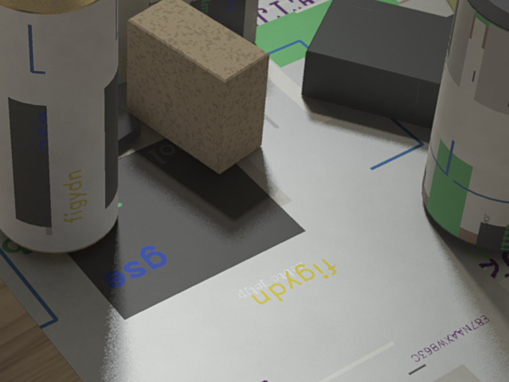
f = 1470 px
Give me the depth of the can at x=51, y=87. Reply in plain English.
It's 55.7 cm away.
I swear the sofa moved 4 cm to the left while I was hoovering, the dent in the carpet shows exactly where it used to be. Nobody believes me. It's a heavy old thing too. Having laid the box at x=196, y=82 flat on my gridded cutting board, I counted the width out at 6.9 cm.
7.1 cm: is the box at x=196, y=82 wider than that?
no
